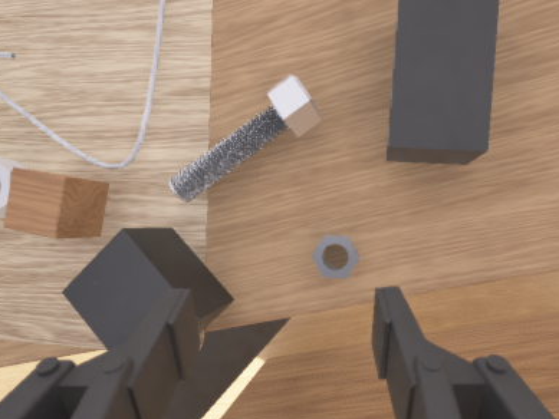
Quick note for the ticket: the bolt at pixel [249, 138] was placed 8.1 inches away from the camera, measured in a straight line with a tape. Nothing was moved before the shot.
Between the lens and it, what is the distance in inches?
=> 8.1 inches
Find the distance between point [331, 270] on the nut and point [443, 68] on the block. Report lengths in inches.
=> 4.5 inches
